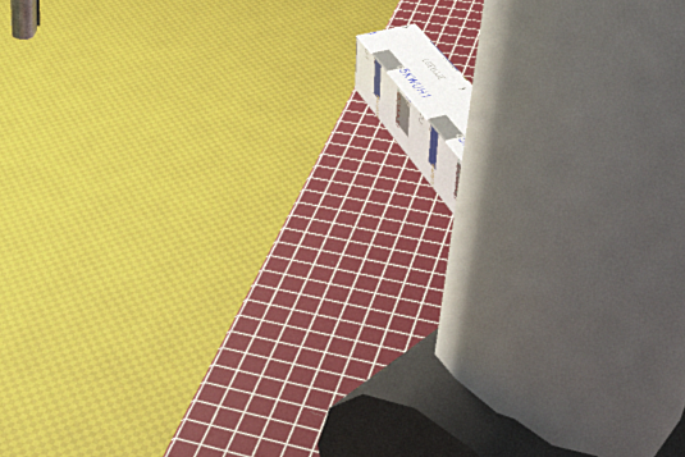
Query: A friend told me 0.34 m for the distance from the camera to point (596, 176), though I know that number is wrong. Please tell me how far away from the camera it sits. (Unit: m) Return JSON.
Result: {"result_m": 0.3}
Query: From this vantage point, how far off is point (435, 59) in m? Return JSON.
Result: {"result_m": 0.73}
